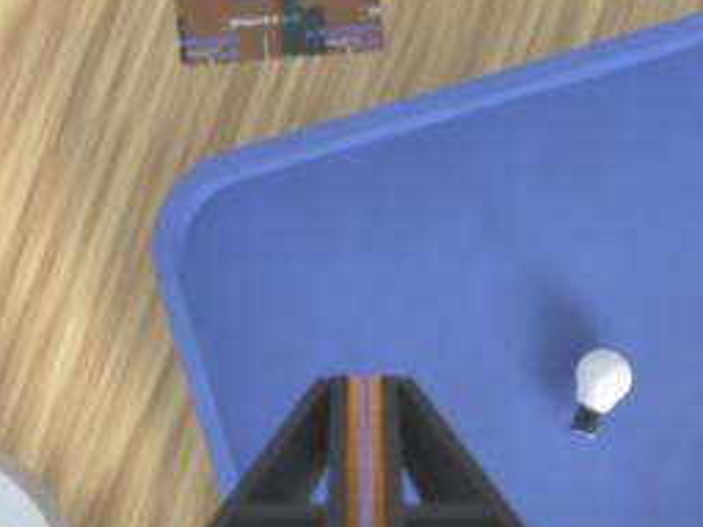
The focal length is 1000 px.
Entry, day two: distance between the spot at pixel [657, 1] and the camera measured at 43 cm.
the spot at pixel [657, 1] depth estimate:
43 cm
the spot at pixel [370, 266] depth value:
41.9 cm
